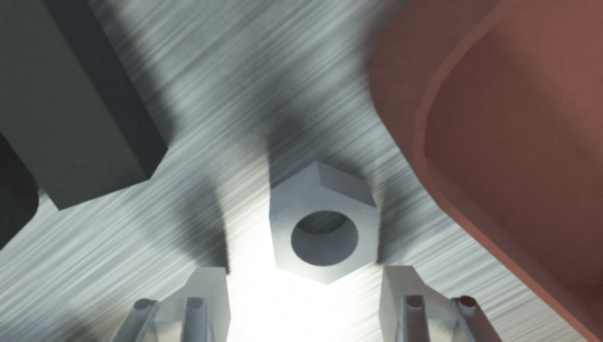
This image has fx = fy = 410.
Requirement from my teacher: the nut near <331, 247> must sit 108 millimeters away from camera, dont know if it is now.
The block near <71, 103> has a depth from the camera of 98 millimeters.
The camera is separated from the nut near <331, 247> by 136 millimeters.
